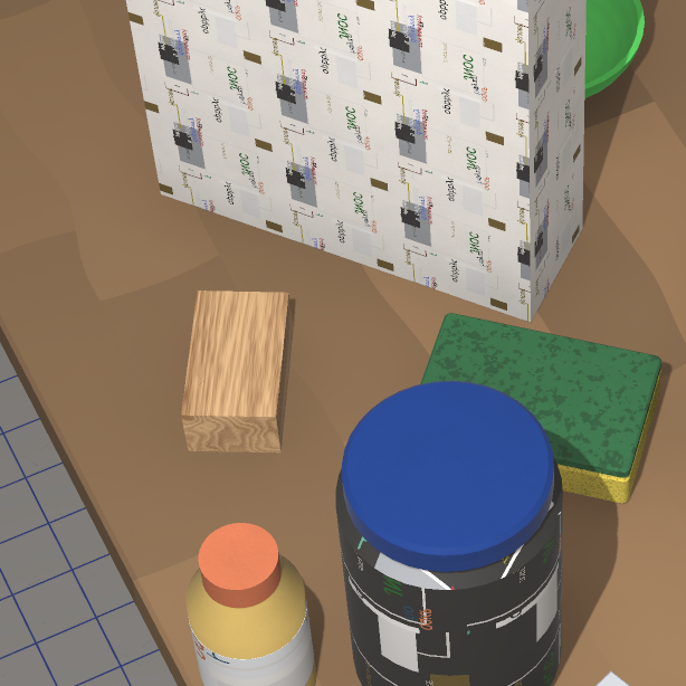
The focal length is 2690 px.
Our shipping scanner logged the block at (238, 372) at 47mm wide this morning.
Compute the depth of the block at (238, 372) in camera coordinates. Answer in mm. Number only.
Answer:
1267
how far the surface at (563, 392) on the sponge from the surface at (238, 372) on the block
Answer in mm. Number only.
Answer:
153
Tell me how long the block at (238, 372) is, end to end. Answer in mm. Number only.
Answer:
79
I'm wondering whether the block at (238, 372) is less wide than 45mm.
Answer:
No.
